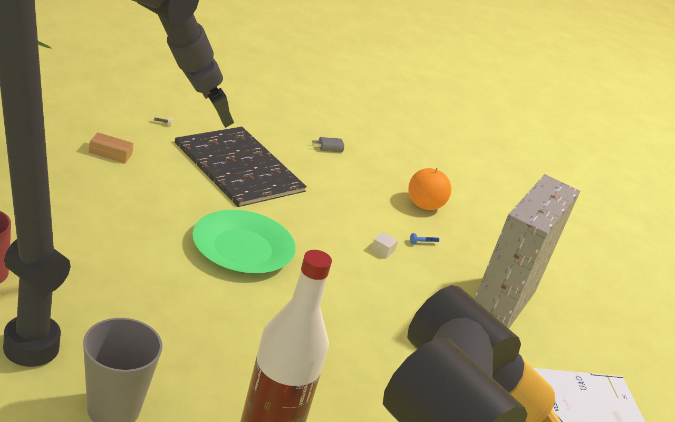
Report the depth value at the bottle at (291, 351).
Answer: About 102.5 cm
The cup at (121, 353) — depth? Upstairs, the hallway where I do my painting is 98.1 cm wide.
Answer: About 115.3 cm
